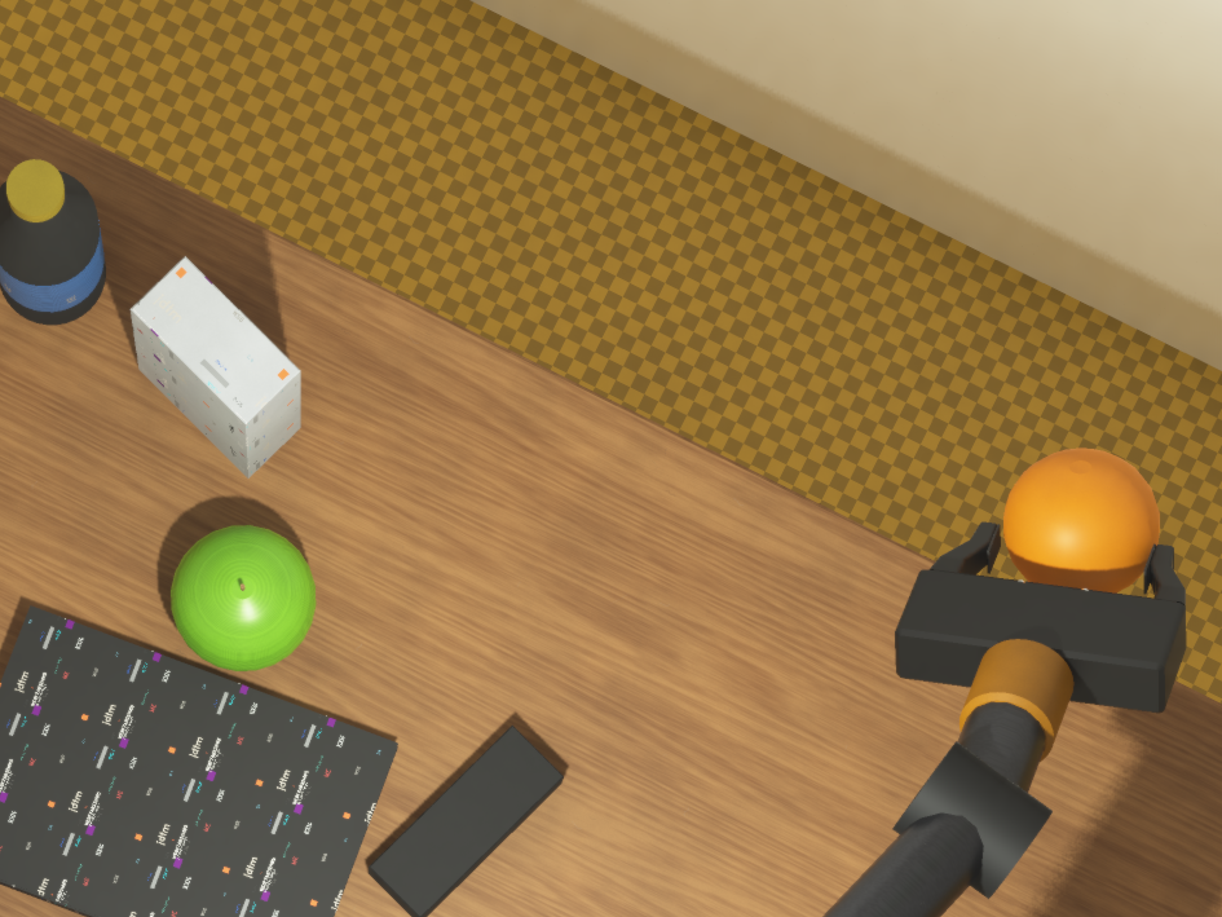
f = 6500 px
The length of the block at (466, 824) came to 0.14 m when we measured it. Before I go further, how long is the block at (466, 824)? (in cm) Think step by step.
Actual size = 14.0 cm (as stated)
No estimate is needed, so the answer is 14.0 cm.
